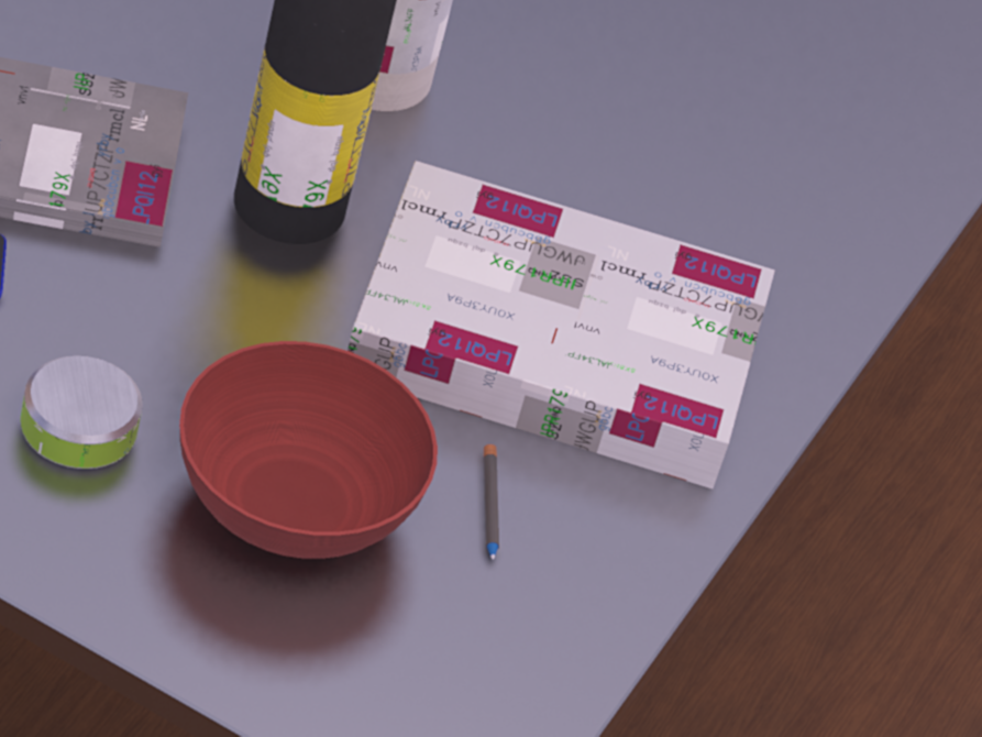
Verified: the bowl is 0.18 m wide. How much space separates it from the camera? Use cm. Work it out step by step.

Physical span ≈ 18.0 cm, as given
Endpoints: (181, 449), (437, 449)
Apparent span = 437 − 181 = 256 px
Focal length ≈ 4060 px
Distance = focal length × physical span ÷ apparent span = 4060 × 18.0 ÷ 256 = 285.5 cm
